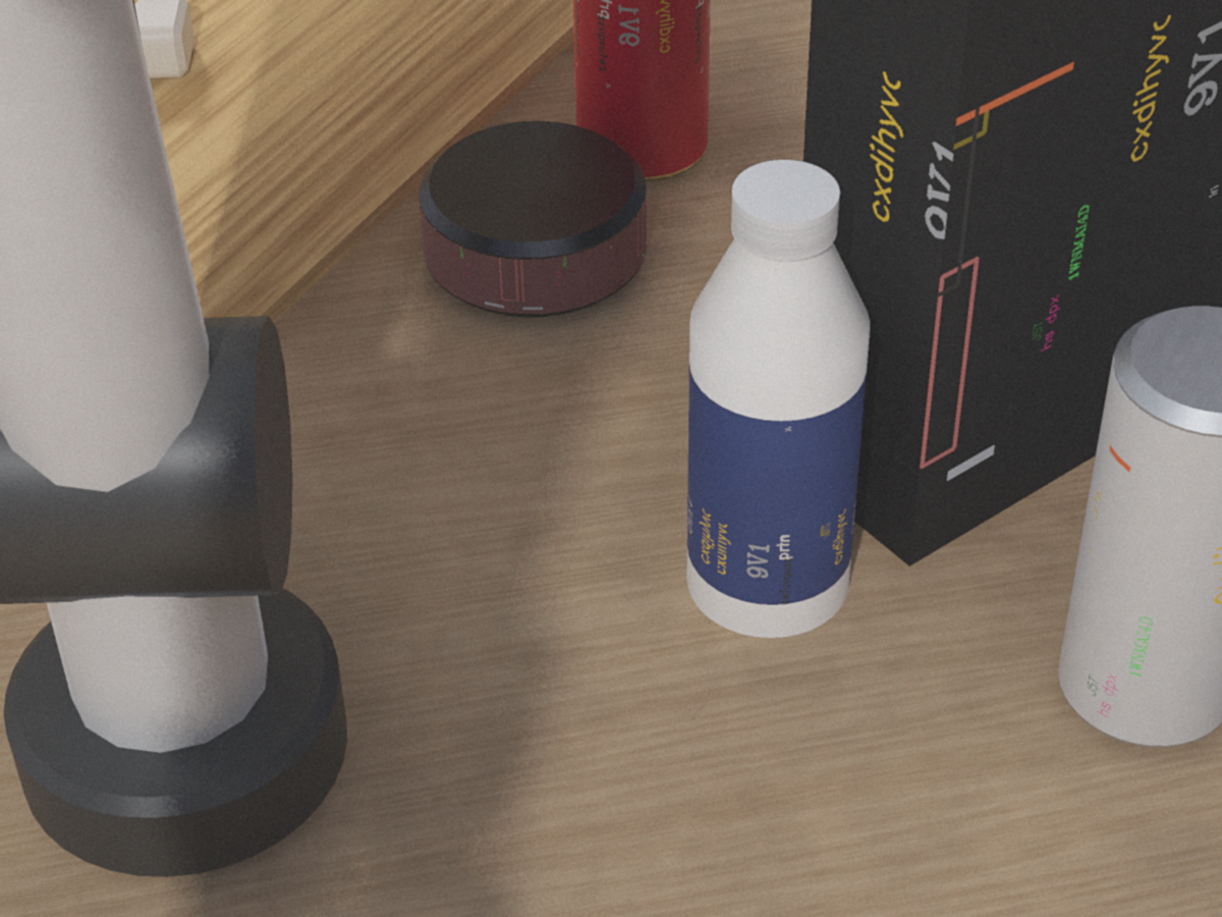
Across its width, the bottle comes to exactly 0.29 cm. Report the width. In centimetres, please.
About 5.1 cm, going by the photo. Is 0.29 cm a typo?

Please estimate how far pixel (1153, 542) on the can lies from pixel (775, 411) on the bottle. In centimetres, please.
11.3 cm

